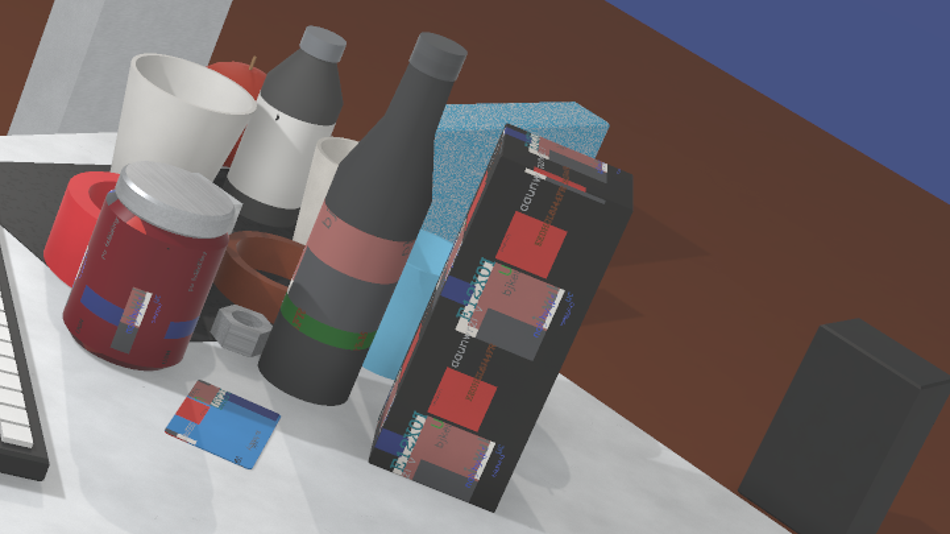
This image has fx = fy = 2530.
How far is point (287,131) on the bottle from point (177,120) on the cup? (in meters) ~0.1 m
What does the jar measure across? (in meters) ~0.07 m
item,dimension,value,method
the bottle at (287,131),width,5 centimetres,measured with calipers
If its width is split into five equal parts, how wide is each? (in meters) 0.01 m
